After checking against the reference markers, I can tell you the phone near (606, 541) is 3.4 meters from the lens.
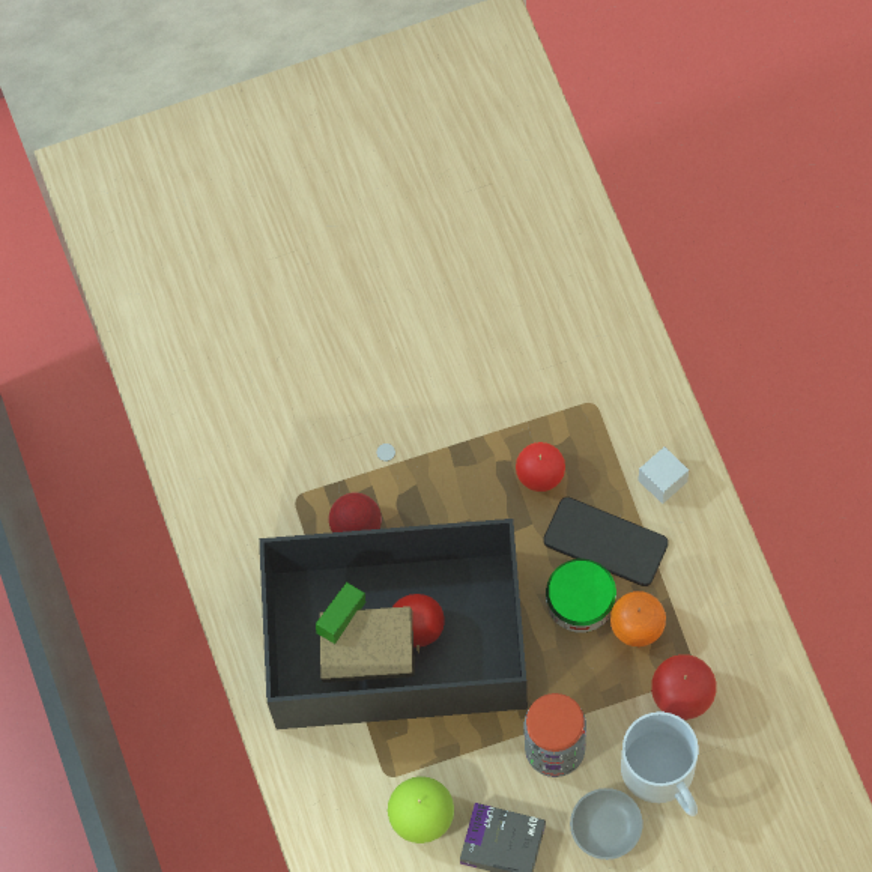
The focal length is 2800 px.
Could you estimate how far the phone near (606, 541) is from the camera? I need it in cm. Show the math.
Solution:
Distance from the camera = 340.0 cm (your figure)
No estimate is needed, so the answer is 340.0 cm.
